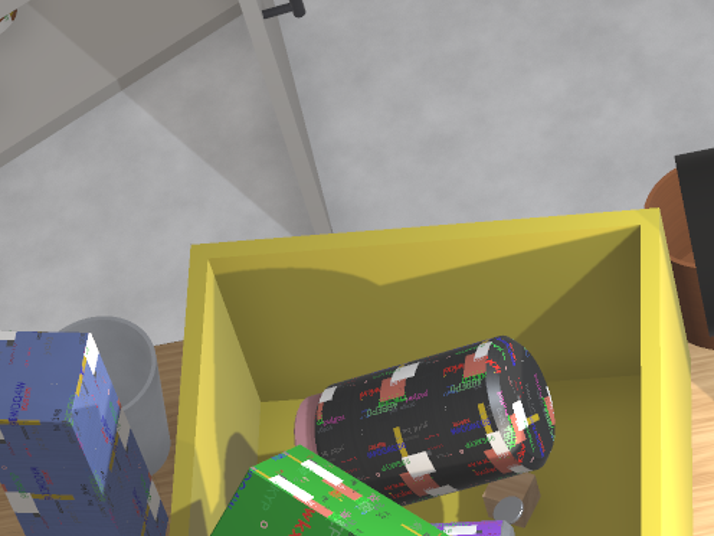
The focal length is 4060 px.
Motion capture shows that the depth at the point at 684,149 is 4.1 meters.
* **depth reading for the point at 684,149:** 4.1 meters.
